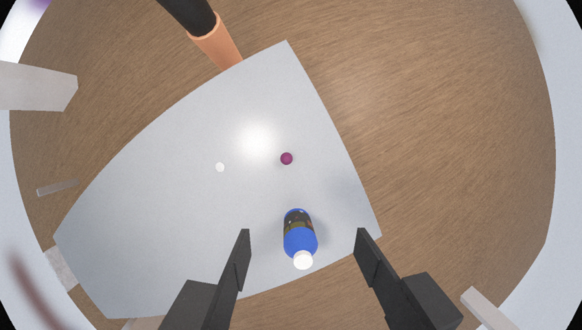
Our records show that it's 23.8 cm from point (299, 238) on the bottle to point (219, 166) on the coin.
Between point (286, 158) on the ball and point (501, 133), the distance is 215.8 cm.
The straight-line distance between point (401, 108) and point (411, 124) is 11.7 cm.
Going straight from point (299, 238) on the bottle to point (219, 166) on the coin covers 23.8 cm.
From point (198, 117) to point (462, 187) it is 177.5 cm.
